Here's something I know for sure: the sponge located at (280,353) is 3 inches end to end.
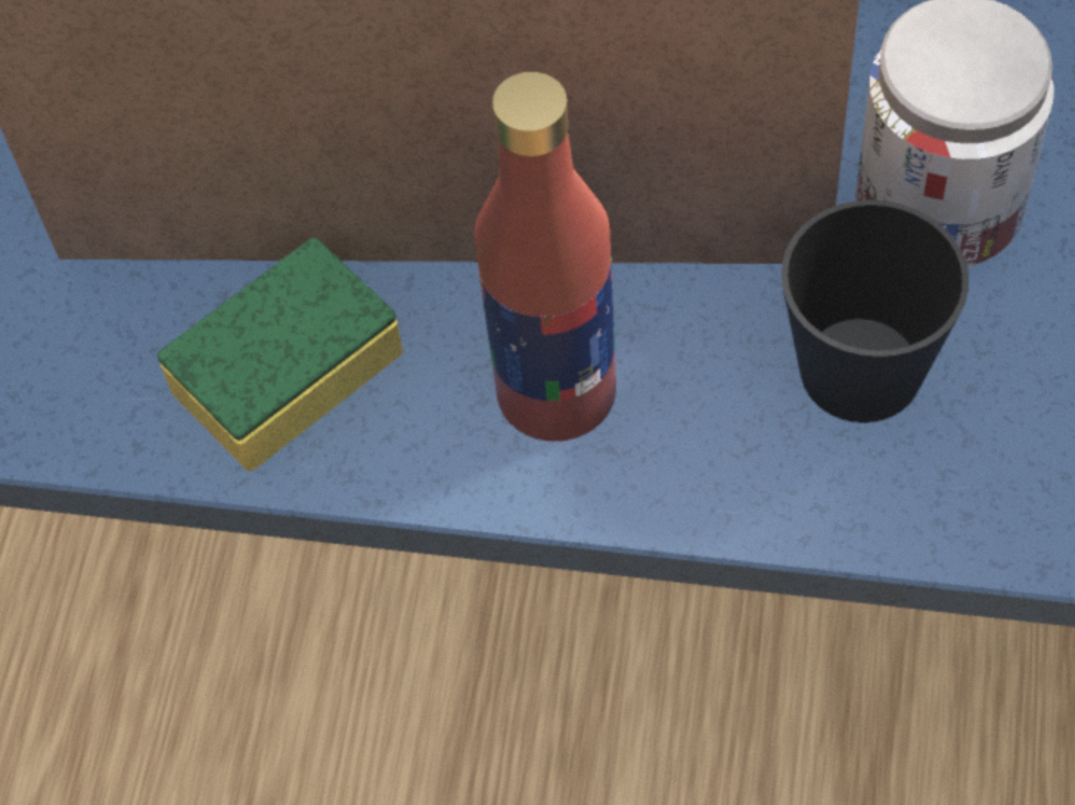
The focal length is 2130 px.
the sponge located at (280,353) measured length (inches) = 3
